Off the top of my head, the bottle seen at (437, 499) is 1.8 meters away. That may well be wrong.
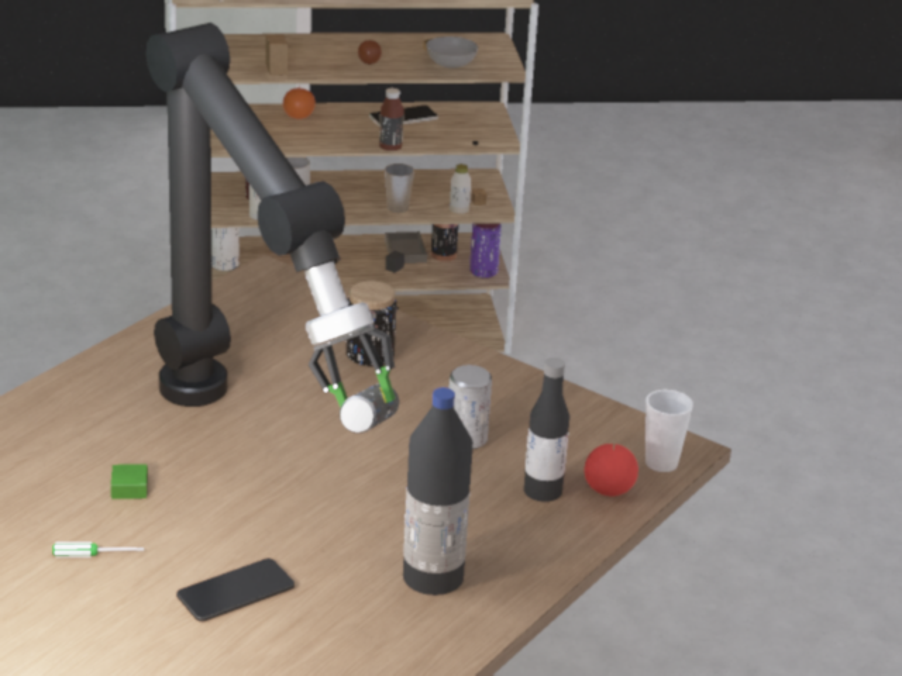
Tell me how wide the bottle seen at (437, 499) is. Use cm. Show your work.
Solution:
Distance ≈ 259.1 cm
Edges: (408, 489), (468, 493)
Size in the image = √((468 - 408)² + (493 - 489)²) = 60 px
Focal length ≈ 1880 px
True size = distance × size in the image / focal length = 259.1 × 60 / 1880 = 8.3 cm
